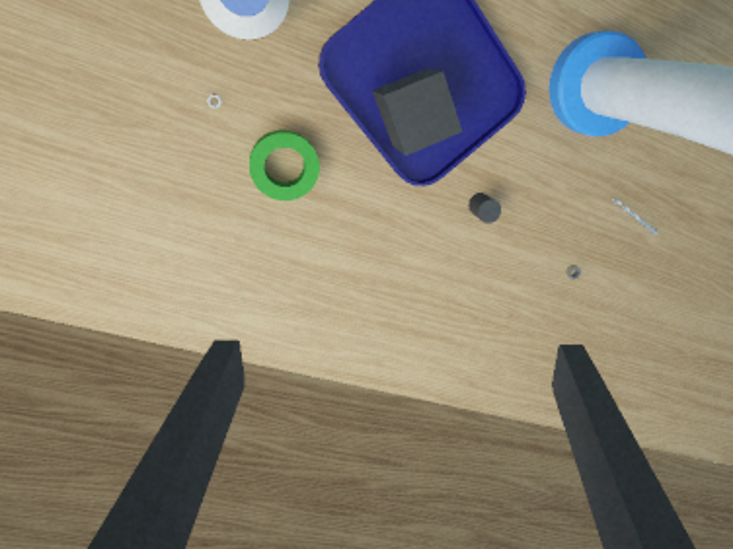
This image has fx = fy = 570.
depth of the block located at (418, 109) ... 43 cm
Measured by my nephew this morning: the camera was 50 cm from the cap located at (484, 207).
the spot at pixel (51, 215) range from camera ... 47 cm
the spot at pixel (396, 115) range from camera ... 43 cm
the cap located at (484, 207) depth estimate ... 50 cm
